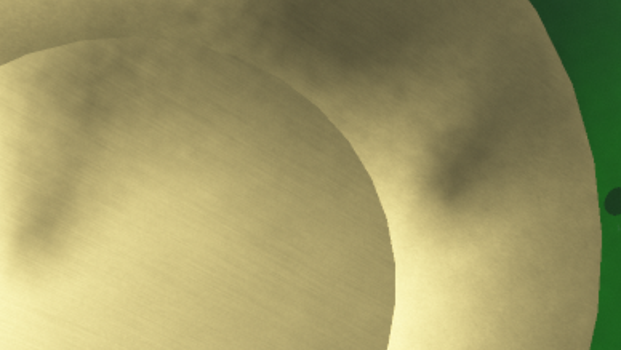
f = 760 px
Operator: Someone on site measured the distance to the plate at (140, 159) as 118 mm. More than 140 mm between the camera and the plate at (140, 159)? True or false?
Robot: False.
